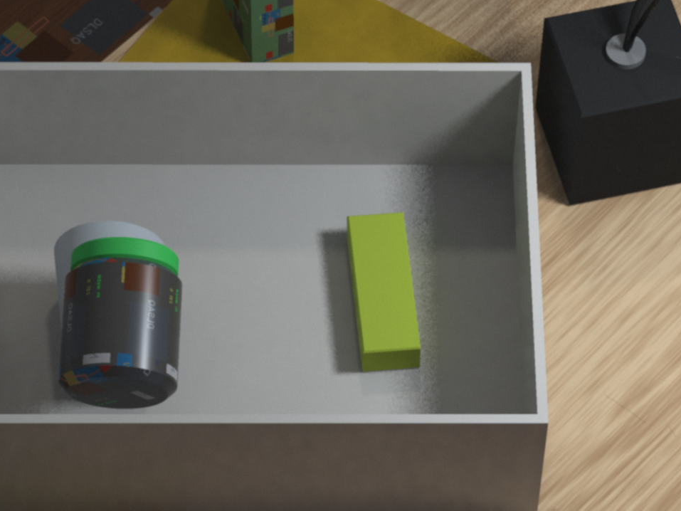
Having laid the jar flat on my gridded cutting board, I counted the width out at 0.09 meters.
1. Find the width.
0.09 meters
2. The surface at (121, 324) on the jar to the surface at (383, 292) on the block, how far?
0.27 meters
